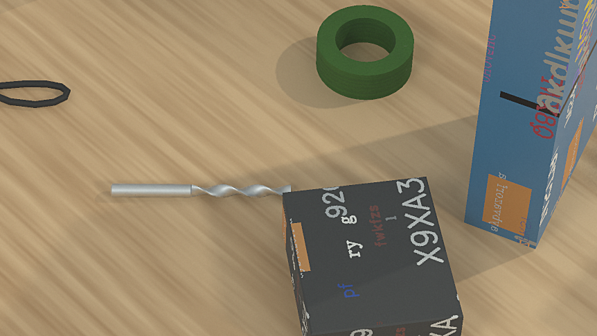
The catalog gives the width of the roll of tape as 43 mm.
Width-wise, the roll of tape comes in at 43 mm.
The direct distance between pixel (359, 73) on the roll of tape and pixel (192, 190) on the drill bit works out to 94 mm.
